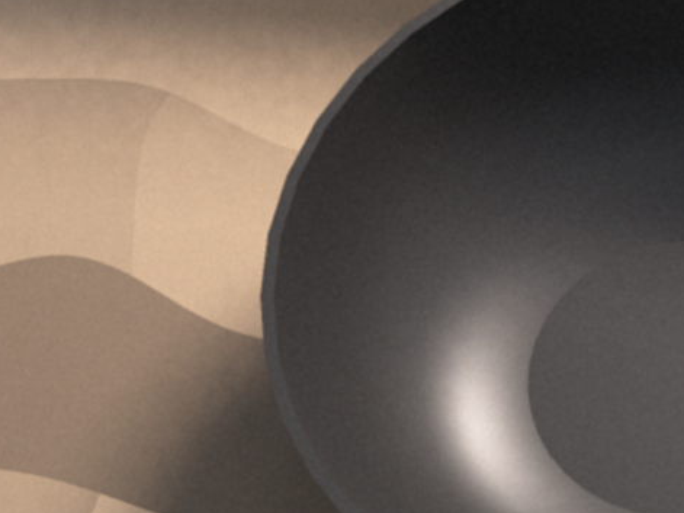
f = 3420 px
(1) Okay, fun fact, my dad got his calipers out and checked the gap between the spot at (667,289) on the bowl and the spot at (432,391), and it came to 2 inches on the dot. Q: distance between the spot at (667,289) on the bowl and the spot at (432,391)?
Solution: That's given as 2 inches.
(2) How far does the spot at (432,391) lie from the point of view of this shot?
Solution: The camera is 25.7 inches from the spot at (432,391).
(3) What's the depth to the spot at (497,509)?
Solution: The camera is 25.2 inches from the spot at (497,509).
